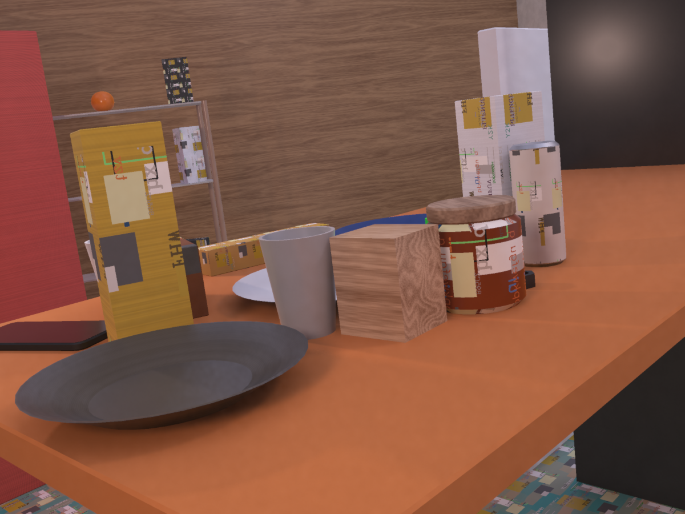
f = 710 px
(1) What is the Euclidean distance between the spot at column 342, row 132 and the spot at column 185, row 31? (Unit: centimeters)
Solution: Approx. 97.7 centimeters
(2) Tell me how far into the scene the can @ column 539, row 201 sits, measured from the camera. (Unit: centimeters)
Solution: Approx. 76.5 centimeters
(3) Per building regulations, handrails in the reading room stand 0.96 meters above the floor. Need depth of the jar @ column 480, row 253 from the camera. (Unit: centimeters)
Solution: Approx. 61.6 centimeters
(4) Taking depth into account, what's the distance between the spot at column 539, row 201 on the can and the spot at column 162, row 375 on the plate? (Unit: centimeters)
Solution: Approx. 43.6 centimeters
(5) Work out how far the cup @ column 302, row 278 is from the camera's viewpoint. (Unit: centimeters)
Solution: Approx. 60.2 centimeters
